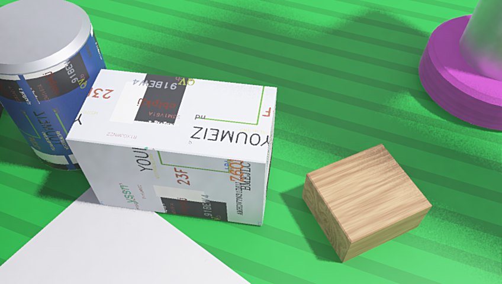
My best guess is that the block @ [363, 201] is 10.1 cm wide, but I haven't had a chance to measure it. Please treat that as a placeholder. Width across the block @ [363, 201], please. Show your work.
Distance: about 30.3 cm
Edge pixels: (317, 221), (409, 178)
Apparent size = sqrt((409 - 317)^2 + (221 - 178)^2) = 102 px
Focal length: about 440 px
Real size = distance * apparent size / focal length = 30.3 * 102 / 440 = 7.0 cm
